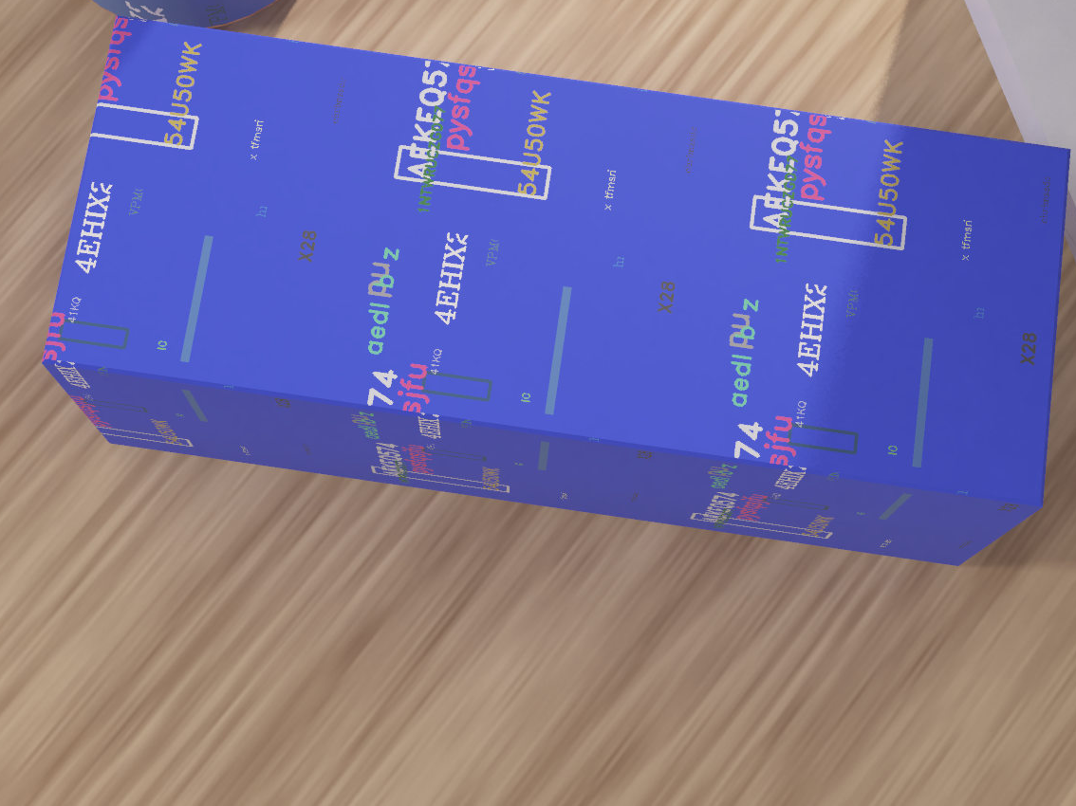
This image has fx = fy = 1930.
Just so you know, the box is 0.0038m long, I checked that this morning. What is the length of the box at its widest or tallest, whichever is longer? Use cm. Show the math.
0.0038m can't be right, so I'll go by the picture.
Distance ≈ 39.1 cm
Endpoints: (71, 225), (1053, 362)
Span in the image = sqrt((1053 - 71)^2 + (362 - 225)^2) = 992 px
Physical span = distance * span in the image / focal length = 39.1 * 992 / 1930 = 20.1 cm
